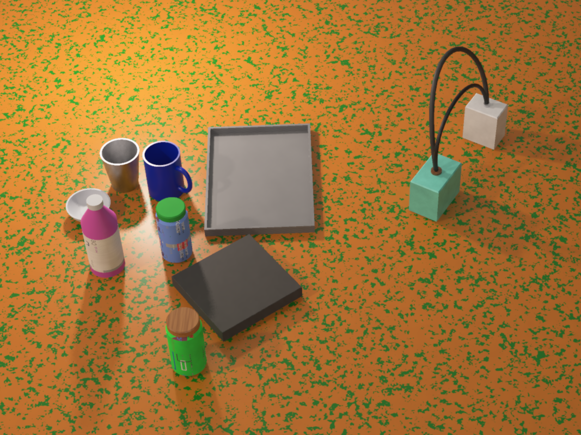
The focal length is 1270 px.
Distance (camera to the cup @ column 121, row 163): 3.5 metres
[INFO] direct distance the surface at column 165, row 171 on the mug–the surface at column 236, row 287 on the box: 0.42 metres
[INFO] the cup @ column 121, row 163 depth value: 3.5 metres
